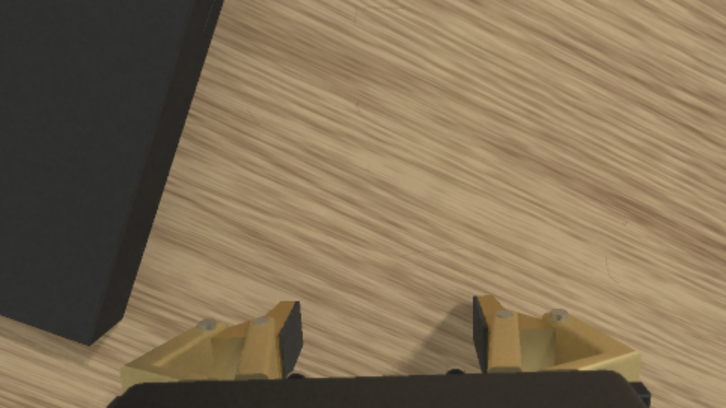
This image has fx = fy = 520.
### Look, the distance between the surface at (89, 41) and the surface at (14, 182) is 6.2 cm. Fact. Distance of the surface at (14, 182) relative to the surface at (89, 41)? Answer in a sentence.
That's given as 6.2 cm.

